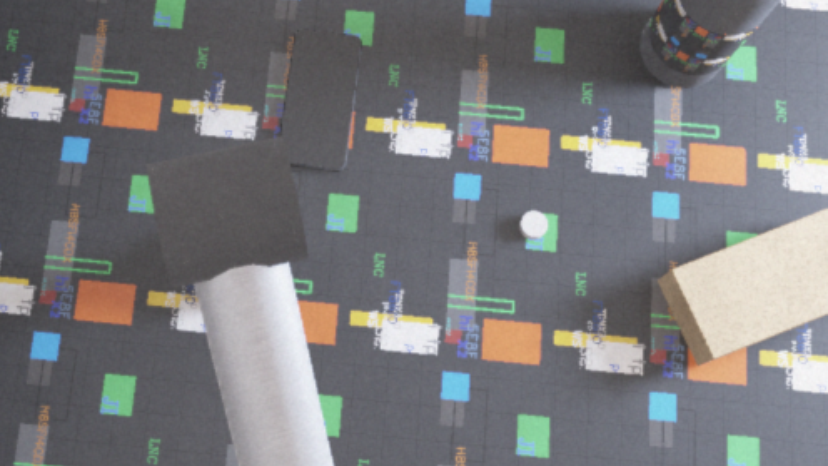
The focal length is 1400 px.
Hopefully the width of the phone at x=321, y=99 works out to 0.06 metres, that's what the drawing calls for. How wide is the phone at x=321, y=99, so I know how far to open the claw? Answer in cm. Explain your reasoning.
Depth ~ 144.2 cm
Opposite edges: (286, 95), (352, 104)
Span in the image = sqrt((352 - 286)**2 + (104 - 95)**2) = 67 px
Actual span = depth * span in the image / focal length = 144.2 * 67 / 1400 = 6.9 cm
